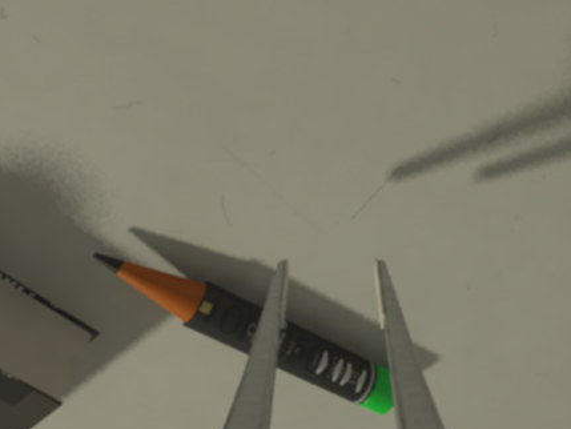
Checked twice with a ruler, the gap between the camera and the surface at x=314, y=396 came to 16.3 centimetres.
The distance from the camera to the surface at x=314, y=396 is 16.3 centimetres.
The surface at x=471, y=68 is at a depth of 10 centimetres.
